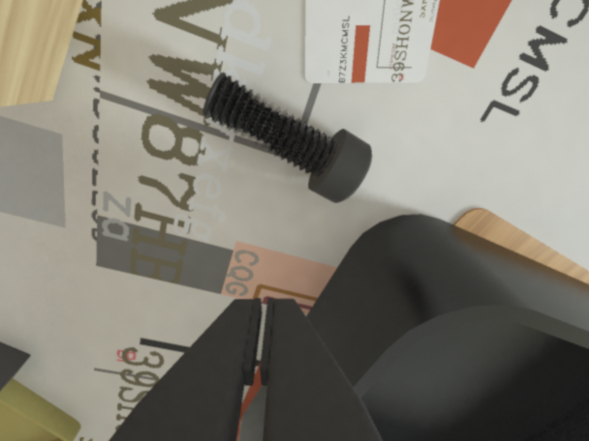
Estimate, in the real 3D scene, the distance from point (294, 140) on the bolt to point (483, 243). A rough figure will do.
12 cm
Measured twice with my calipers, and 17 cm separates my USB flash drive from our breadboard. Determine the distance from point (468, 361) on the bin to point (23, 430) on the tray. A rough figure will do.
38 cm
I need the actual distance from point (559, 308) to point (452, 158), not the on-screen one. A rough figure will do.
8 cm
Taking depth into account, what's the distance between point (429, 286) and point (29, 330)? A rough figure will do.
26 cm
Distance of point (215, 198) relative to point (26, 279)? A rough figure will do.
13 cm
